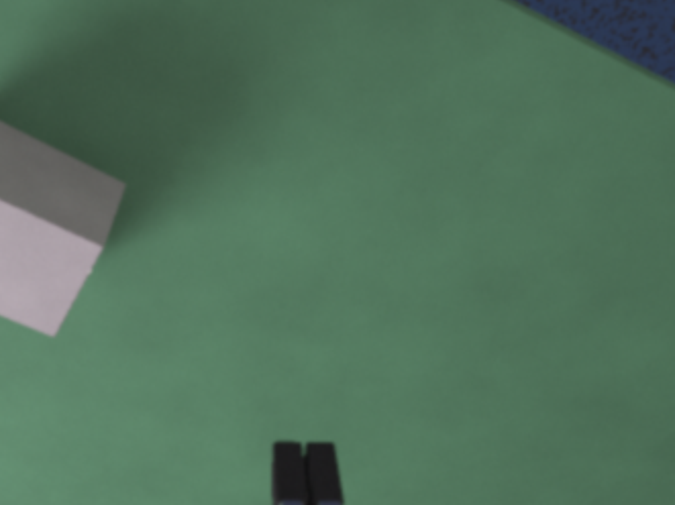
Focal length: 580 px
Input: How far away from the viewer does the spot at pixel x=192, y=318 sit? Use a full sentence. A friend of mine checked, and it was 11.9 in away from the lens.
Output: Relative to the camera, the spot at pixel x=192, y=318 sits at a depth of 11.9 in.
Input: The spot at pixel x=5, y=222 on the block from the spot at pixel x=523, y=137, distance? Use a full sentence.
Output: As the crow flies, the spot at pixel x=5, y=222 on the block to the spot at pixel x=523, y=137 is 8.6 in.
